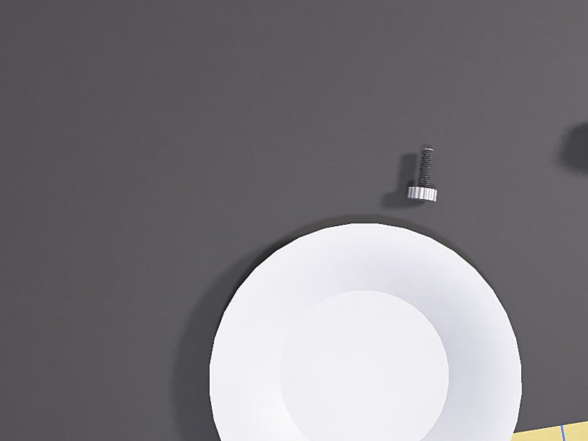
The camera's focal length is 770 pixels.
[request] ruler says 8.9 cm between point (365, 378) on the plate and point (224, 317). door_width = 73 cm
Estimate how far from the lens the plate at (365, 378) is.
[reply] about 44.7 cm
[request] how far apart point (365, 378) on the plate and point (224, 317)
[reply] 8.9 cm
